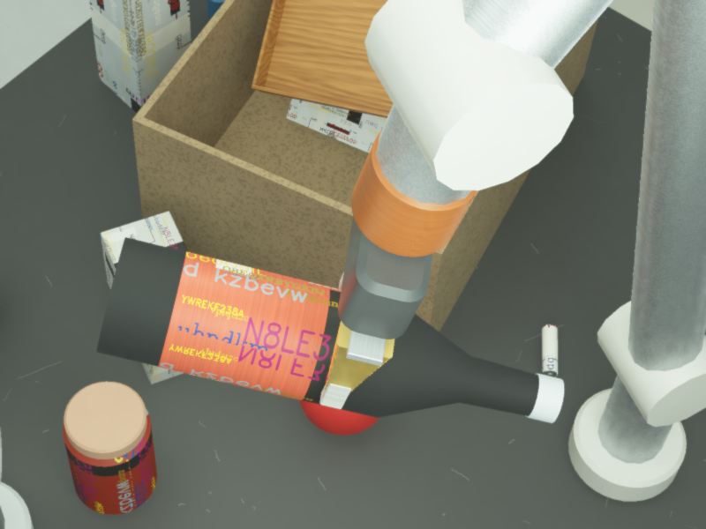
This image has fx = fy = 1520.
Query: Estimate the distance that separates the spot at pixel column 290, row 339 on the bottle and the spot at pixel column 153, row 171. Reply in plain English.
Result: The distance is about 47.2 cm.
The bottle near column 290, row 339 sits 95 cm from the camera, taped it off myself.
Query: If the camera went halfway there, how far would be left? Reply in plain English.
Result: That comes to 47.5 cm.
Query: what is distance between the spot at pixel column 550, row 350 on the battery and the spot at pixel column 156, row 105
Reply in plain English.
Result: I get 42.3 cm.
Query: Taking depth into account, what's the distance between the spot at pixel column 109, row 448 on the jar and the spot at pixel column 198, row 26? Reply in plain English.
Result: Straight line: 58.3 cm.
